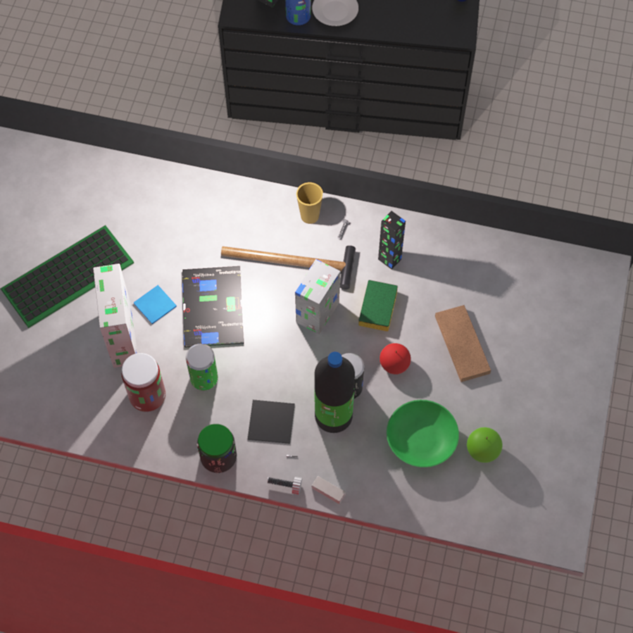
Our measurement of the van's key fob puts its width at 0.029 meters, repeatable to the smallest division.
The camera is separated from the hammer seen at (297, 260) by 3.1 meters.
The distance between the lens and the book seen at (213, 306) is 3 meters.
